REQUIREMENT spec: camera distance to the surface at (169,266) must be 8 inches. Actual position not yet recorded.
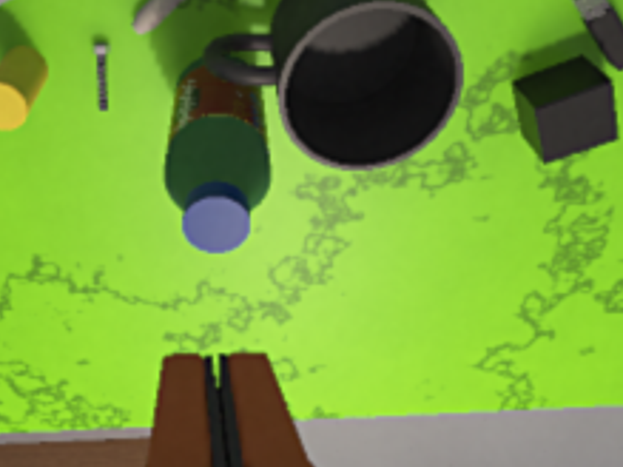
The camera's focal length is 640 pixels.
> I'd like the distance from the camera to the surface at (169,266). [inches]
18 inches.
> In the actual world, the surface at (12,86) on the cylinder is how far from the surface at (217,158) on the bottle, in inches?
4.8 inches.
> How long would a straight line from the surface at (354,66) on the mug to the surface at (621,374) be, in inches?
13.8 inches.
